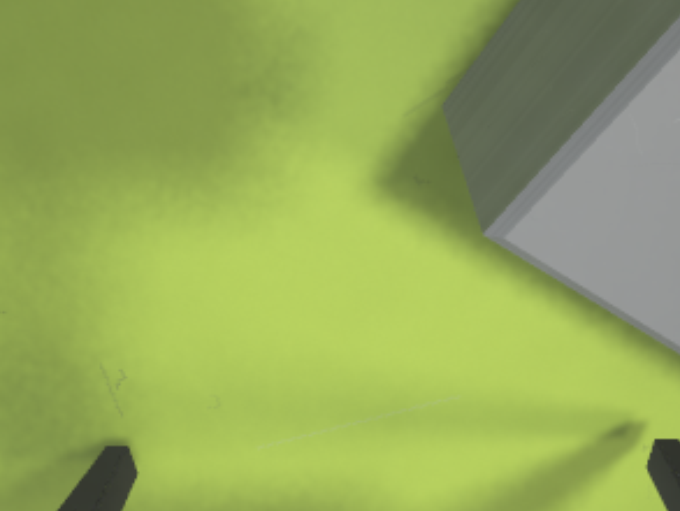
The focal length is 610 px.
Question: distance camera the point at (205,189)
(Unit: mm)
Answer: 92 millimetres

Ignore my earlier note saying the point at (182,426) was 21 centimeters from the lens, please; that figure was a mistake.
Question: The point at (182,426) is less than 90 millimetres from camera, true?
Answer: no

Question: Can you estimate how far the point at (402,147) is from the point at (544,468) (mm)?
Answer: 83 millimetres

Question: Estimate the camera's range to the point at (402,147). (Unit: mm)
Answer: 88 millimetres

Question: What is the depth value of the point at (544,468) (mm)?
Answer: 129 millimetres

